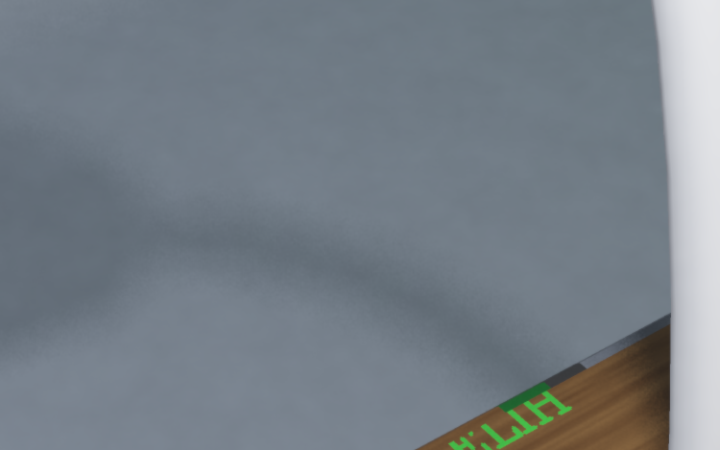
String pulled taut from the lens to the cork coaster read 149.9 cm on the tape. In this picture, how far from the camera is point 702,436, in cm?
28.3
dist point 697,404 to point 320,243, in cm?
127.8
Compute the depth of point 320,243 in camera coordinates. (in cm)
155.3
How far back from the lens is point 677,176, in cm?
25.7
